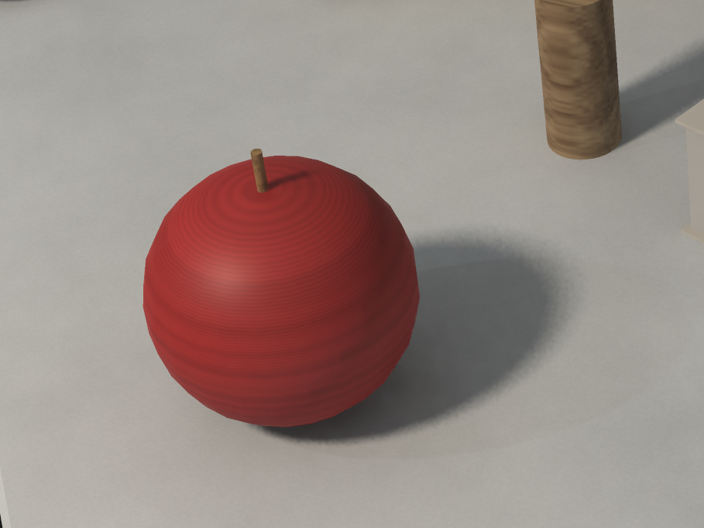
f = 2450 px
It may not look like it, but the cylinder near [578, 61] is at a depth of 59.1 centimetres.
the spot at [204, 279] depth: 51.2 centimetres.
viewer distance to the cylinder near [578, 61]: 59.1 centimetres.
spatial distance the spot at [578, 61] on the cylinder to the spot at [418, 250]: 6 centimetres.
